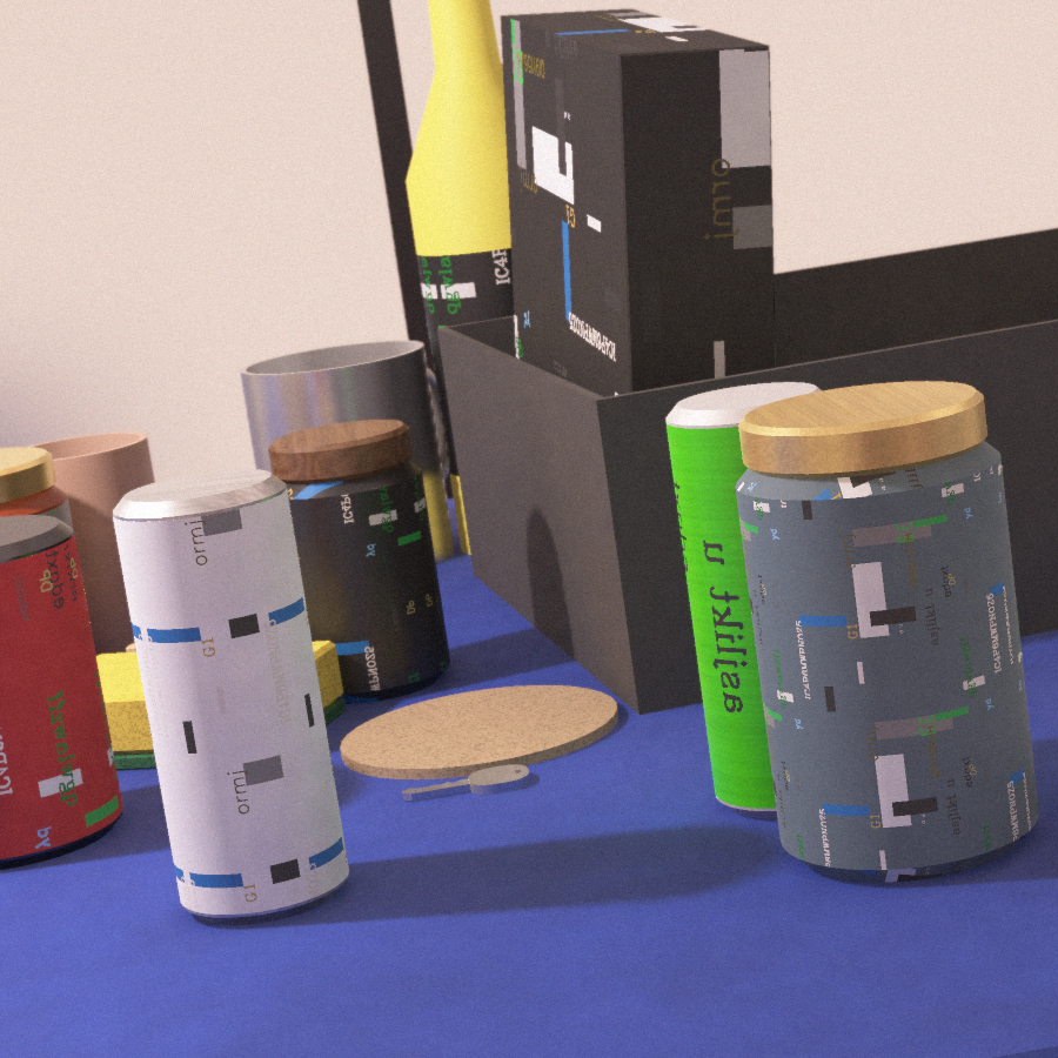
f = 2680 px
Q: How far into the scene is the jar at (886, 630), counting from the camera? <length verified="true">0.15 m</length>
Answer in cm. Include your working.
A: Real span: about 15.0 cm (as stated)
Edges: (858, 385), (911, 880)
Span in pixels = sqrt((911 - 858)^2 + (880 - 385)^2) = 498 px
Distance = focal length * real span / span in pixels = 2680 * 15.0 / 498 = 80.7 cm
